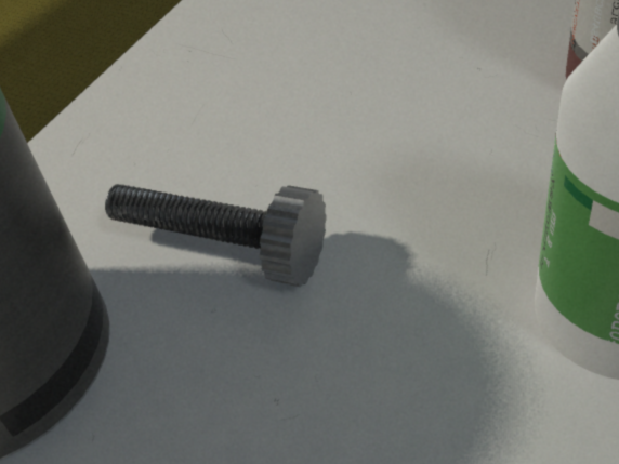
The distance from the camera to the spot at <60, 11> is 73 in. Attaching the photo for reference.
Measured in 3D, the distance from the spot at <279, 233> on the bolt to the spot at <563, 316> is 3.2 in.
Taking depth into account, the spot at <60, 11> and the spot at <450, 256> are 70.7 in apart.
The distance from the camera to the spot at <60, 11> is 73 in.
